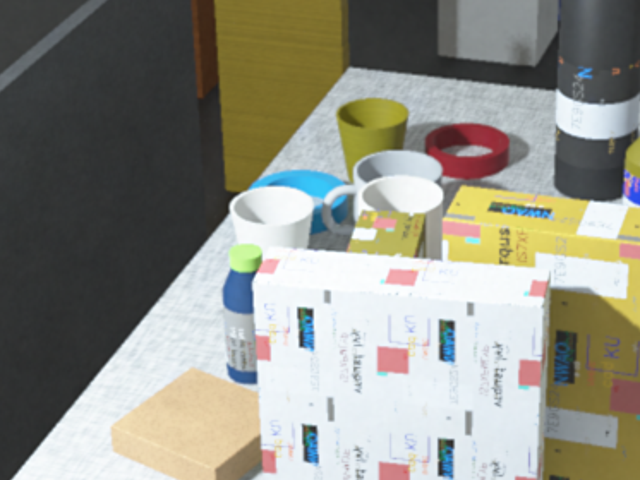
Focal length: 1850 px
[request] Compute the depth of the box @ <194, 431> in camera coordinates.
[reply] 1.6 meters
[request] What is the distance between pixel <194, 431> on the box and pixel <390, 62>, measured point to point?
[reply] 2.41 meters
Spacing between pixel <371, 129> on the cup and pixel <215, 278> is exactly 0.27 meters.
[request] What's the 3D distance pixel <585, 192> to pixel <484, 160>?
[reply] 0.13 meters
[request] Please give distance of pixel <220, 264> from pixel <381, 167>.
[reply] 0.21 meters
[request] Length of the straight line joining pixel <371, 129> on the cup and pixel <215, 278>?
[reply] 0.27 meters
